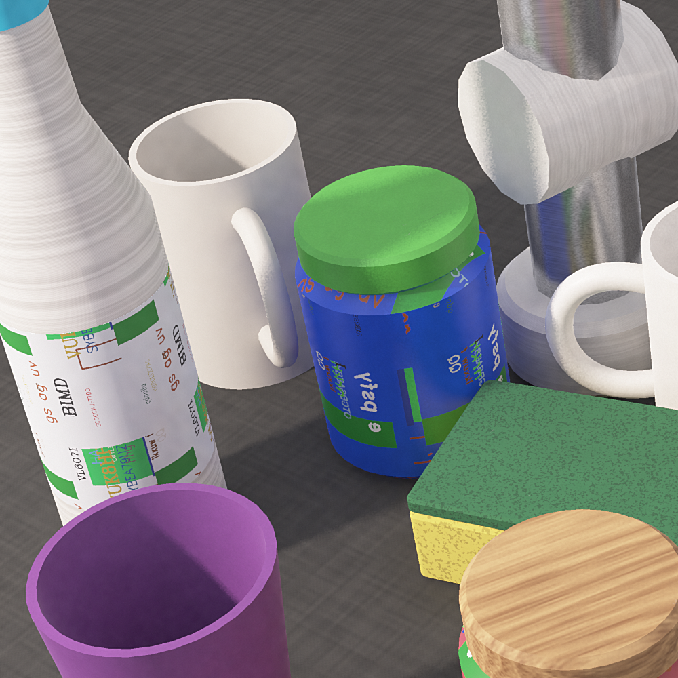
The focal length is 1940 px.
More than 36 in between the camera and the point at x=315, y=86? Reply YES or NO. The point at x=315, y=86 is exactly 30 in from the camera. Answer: NO
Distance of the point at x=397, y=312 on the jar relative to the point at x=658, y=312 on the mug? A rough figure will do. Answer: 3 in
